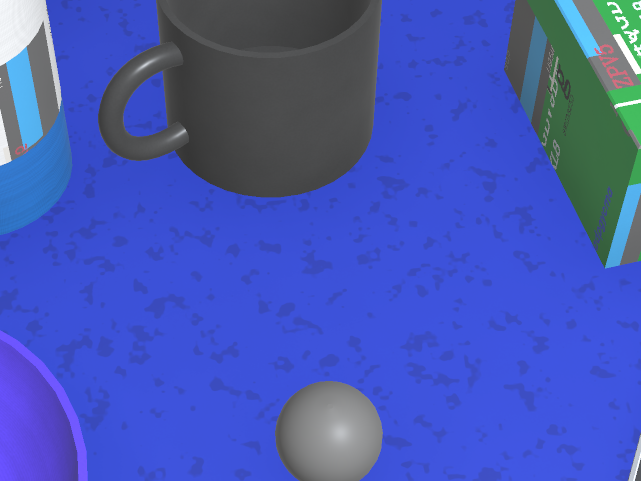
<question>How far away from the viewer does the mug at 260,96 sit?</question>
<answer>Roughly 55.7 centimetres from the viewpoint.</answer>
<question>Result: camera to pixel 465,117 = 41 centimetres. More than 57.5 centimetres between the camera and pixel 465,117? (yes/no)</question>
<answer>no</answer>
